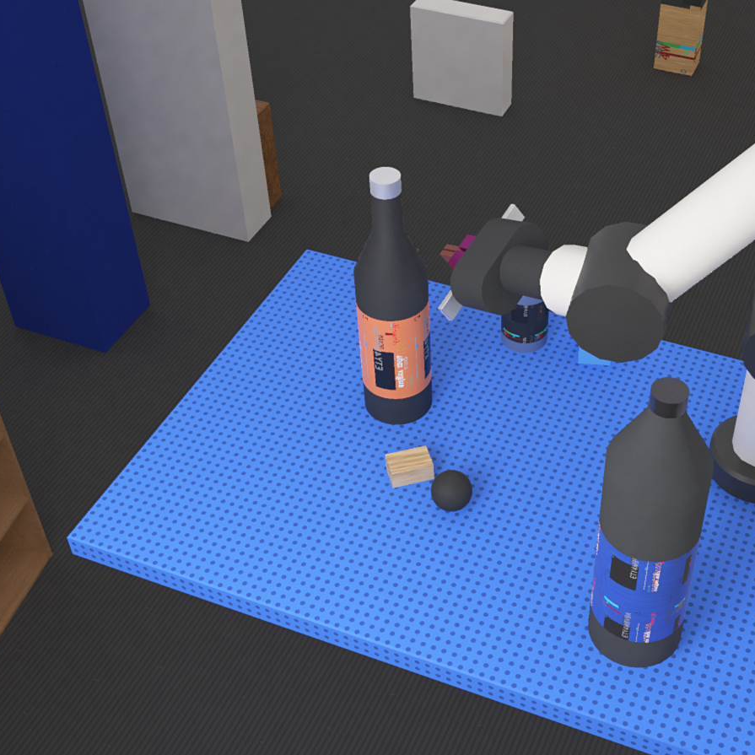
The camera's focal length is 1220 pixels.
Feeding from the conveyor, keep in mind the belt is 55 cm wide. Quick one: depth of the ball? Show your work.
Physical size ≈ 4.1 cm
Opposite edges: (431, 490), (471, 490)
Apparent size = 471 − 431 = 40 px
Distance from the camera = focal length × physical size ÷ apparent size = 1220 × 4.1 ÷ 40 = 125.0 cm
